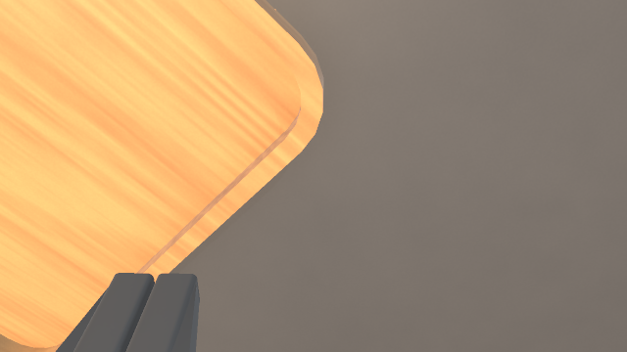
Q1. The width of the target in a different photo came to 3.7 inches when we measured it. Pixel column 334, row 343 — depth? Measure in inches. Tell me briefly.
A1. The camera is 9 inches from pixel column 334, row 343.

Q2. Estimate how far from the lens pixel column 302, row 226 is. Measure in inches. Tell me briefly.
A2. Its depth is about 7.8 inches.

